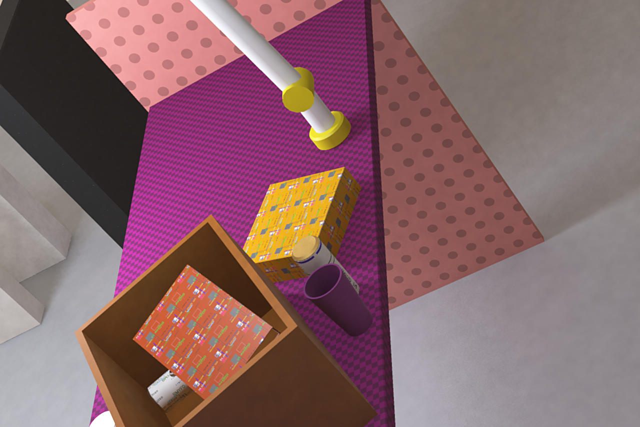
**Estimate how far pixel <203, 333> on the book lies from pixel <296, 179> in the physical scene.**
51 centimetres.

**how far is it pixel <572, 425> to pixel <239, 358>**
125 centimetres.

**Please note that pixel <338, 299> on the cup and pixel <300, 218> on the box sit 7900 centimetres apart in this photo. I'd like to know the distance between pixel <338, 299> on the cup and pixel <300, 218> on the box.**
Roughly 31 centimetres. The 7900 centimetres figure must have the wrong number or unit.

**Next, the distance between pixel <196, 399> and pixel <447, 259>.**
136 centimetres.

